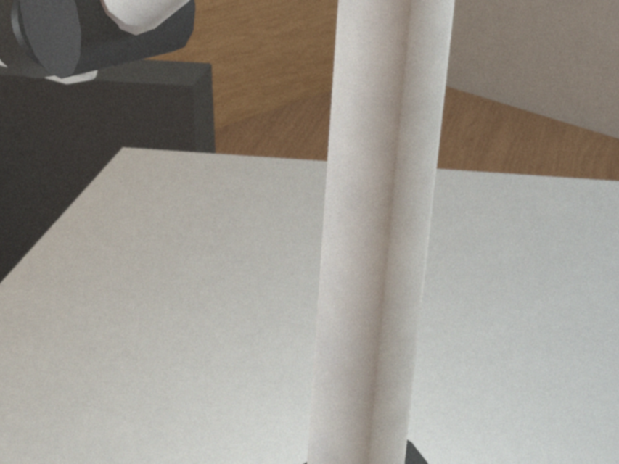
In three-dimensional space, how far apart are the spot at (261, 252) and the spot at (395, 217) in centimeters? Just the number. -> 89.6
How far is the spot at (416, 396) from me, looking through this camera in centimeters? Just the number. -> 134.3
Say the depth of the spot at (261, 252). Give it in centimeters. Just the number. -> 161.8
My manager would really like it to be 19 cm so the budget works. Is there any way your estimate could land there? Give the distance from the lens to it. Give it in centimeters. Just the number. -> 161.8
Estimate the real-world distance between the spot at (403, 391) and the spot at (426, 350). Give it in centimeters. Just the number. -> 63.3
